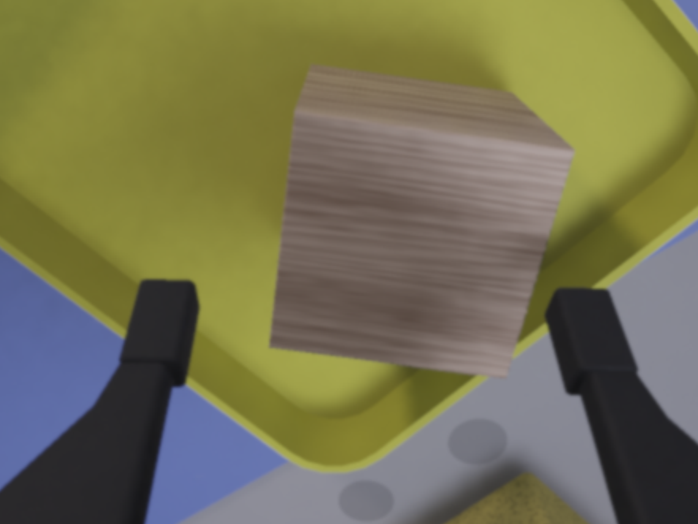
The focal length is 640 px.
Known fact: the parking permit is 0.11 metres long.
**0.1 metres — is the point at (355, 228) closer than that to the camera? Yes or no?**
no

